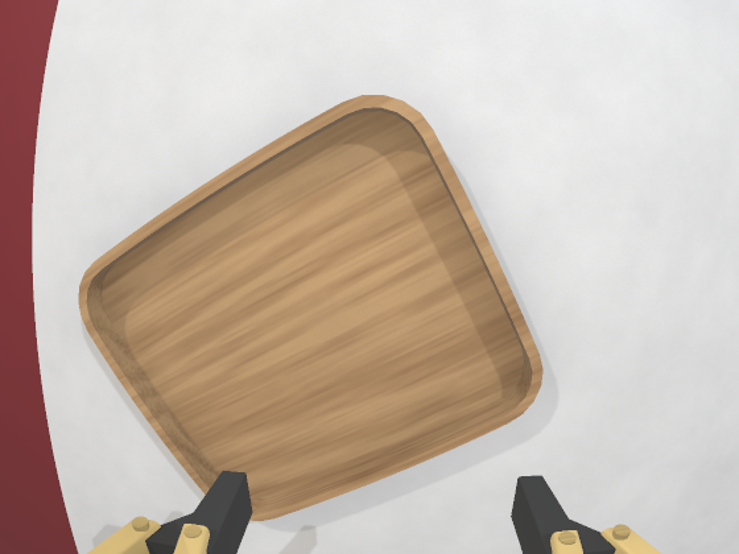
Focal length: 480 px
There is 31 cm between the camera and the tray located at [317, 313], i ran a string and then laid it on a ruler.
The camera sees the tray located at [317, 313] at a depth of 31 cm.
